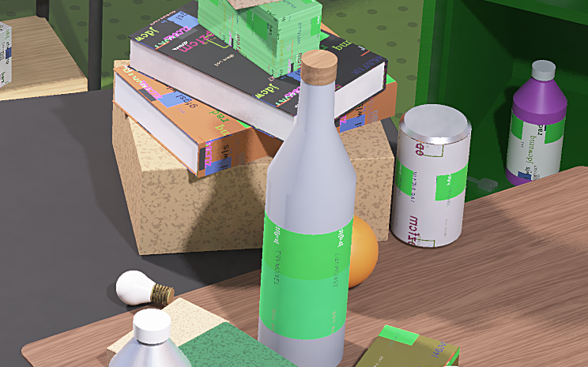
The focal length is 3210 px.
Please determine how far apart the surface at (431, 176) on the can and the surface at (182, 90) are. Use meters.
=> 0.24 meters
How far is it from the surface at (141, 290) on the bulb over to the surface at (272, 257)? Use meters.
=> 0.16 meters
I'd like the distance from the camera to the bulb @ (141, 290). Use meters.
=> 2.86 meters
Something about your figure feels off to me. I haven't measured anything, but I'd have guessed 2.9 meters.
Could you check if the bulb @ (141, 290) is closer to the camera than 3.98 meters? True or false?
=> true
